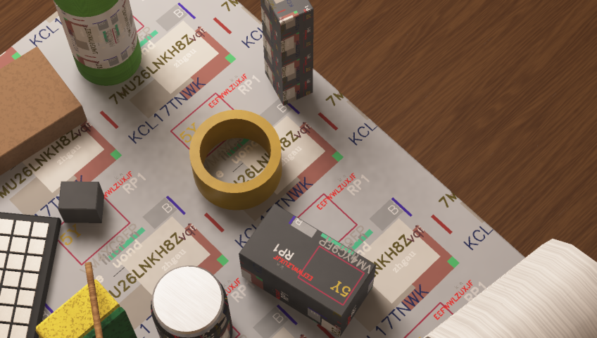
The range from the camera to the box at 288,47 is 49.9in.
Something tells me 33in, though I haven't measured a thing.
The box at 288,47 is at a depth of 49.9in.
